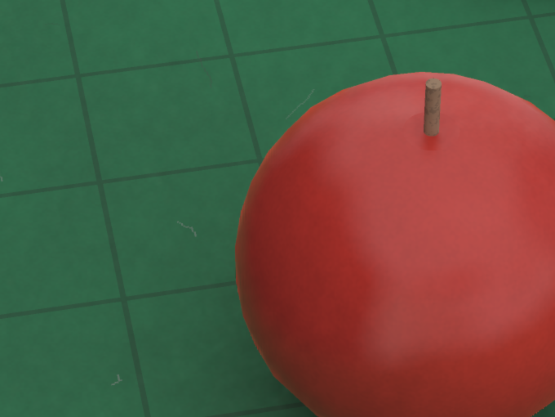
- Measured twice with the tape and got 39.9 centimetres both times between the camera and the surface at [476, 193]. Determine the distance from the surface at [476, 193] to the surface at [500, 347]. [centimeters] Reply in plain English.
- Straight-line distance, the surface at [476, 193] to the surface at [500, 347]: 2.4 centimetres.
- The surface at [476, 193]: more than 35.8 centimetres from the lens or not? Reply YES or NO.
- YES
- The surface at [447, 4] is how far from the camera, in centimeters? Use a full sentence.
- The camera sees the surface at [447, 4] at a depth of 52 centimetres.
